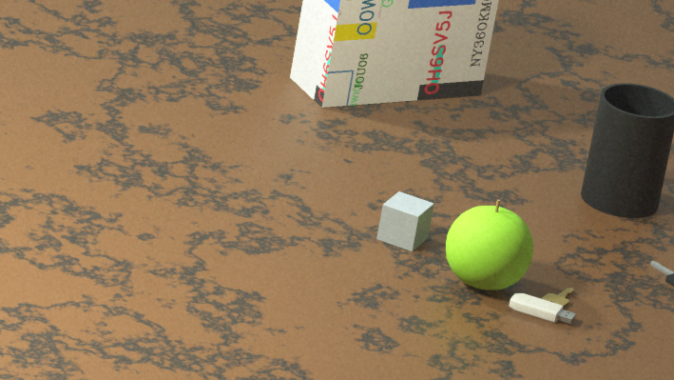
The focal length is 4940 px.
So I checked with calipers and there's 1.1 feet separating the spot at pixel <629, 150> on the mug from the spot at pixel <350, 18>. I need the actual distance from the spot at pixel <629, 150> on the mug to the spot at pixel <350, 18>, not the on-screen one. 1.1 feet.
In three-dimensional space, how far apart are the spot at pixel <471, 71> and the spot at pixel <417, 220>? About 1.3 feet.
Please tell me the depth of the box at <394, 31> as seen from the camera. About 16.8 feet.
